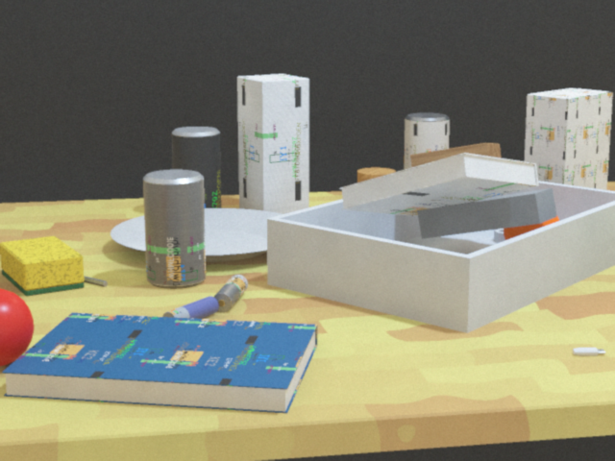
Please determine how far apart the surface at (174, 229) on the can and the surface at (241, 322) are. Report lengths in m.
about 0.2 m
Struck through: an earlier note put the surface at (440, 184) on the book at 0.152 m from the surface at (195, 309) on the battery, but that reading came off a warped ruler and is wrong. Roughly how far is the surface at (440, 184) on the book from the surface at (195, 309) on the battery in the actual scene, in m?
about 0.284 m
